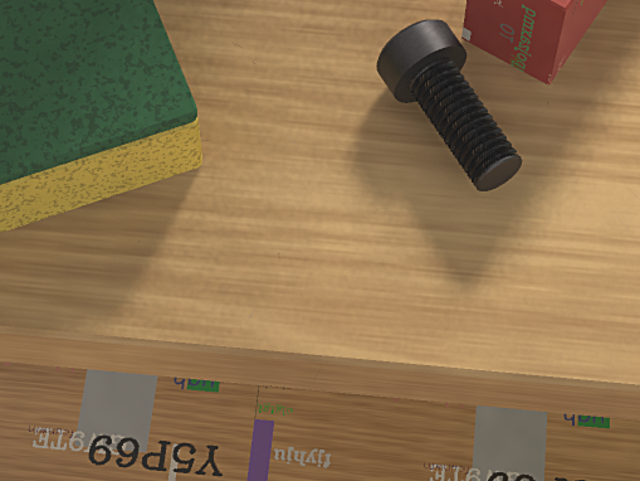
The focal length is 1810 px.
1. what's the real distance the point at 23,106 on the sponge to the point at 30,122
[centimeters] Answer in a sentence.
I'd say 0.7 cm.
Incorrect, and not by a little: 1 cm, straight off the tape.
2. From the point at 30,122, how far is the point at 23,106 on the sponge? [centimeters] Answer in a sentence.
I get 1 cm.
